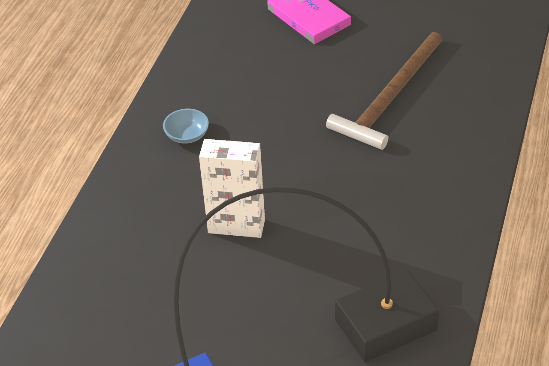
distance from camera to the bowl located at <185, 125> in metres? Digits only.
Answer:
2.08
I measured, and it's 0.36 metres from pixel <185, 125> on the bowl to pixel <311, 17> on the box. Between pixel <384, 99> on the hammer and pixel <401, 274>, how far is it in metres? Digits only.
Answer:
0.43
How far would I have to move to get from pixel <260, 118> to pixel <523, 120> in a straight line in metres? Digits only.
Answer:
0.47
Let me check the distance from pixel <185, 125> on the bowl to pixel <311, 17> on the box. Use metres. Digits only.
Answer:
0.36
